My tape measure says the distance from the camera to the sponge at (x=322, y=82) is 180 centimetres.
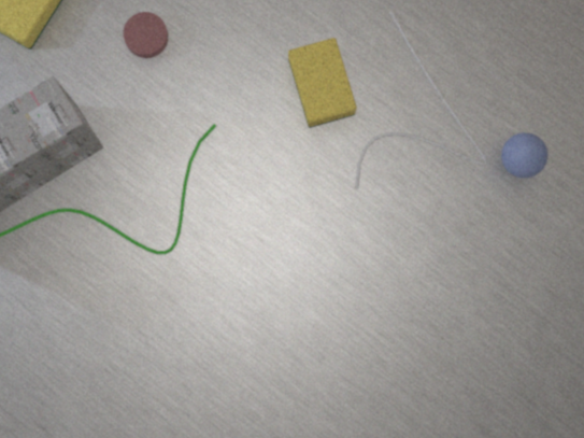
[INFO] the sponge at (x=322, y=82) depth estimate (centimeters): 180
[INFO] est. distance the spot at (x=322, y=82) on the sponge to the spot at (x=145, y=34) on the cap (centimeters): 32.5
